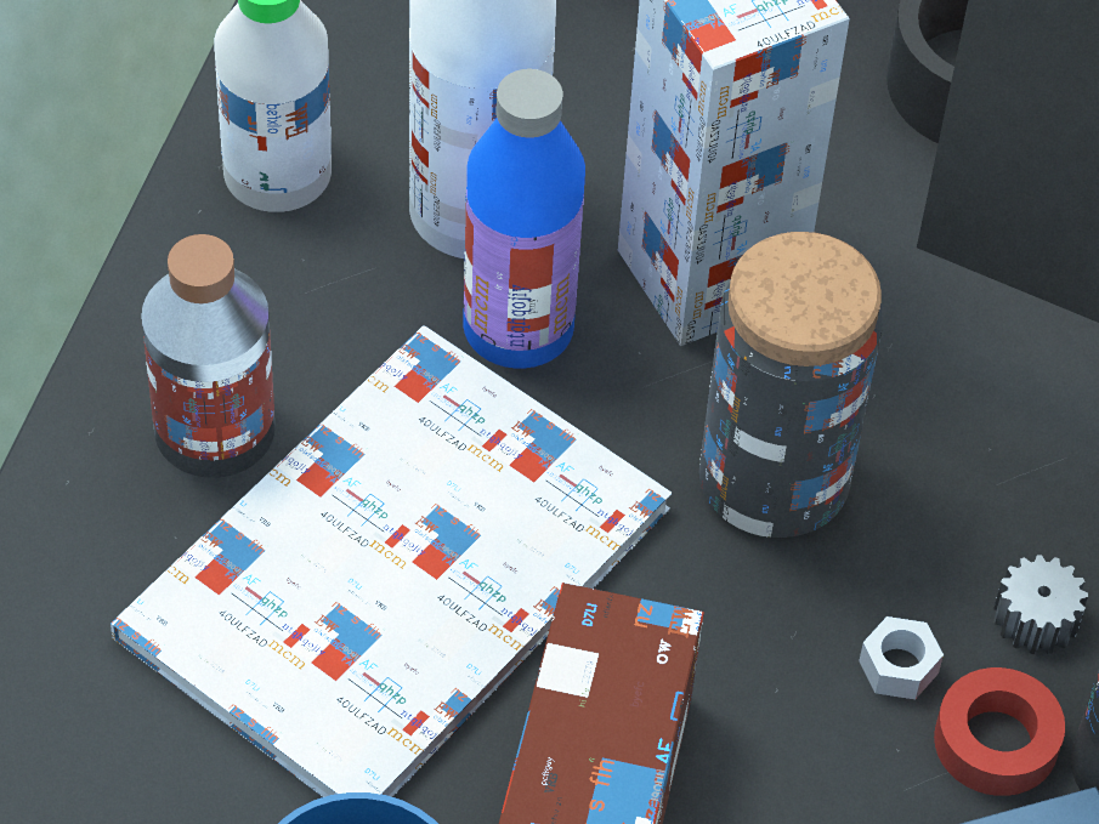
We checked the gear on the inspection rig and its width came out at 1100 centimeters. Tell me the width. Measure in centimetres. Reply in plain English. About 4 centimeters, going by the photo. Is 1100 centimeters a typo?
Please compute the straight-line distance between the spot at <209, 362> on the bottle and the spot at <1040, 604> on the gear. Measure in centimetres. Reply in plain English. They're about 40 centimeters apart.
